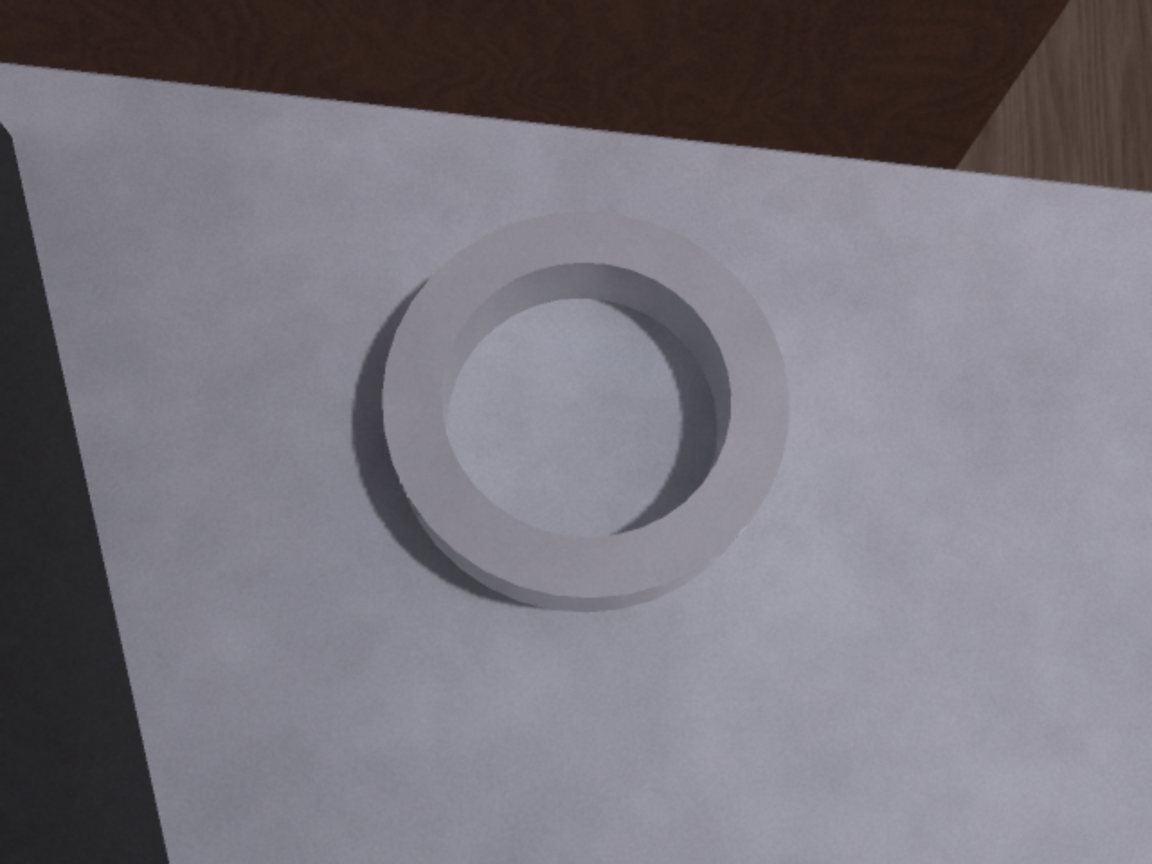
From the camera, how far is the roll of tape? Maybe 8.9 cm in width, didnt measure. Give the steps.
Physical size ≈ 10.7 cm
Edges: (442, 266), (726, 550)
Size in pixels = √((726 - 442)² + (550 - 266)²) = 402 px
Focal length ≈ 1180 px
Depth = focal length · physical size / size in pixels = 1180 · 10.7 / 402 = 31.4 cm
